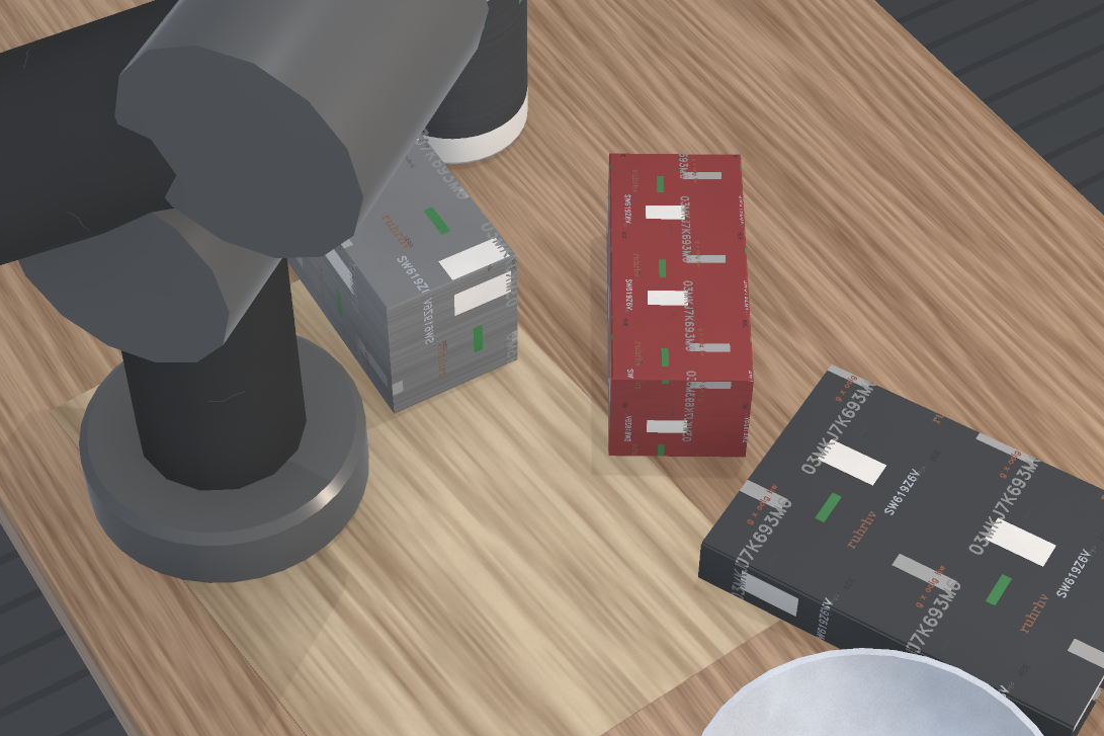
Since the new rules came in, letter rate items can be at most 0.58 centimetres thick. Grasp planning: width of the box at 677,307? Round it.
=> 6 centimetres.
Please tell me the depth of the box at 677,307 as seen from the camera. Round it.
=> 106 centimetres.
